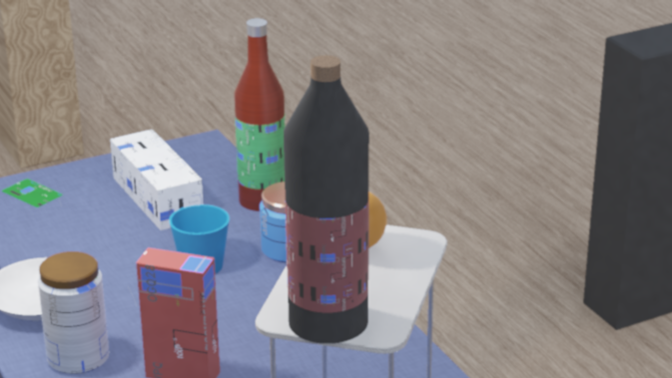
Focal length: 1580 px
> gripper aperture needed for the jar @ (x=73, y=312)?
Roughly 0.3ft
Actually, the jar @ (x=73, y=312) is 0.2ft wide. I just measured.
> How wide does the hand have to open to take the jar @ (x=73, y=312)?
0.2ft
